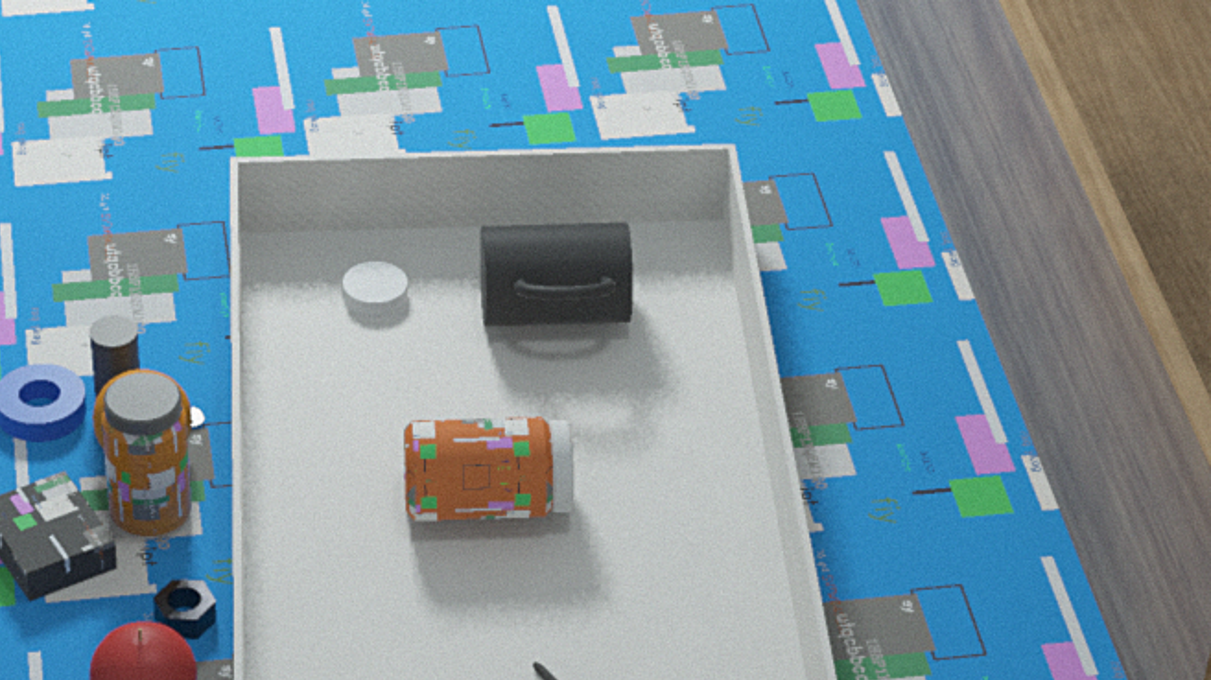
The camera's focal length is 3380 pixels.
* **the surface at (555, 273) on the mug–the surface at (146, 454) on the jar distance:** 0.37 metres
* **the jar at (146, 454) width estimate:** 0.06 metres
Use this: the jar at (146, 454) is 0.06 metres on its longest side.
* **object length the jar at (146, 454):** 0.06 metres
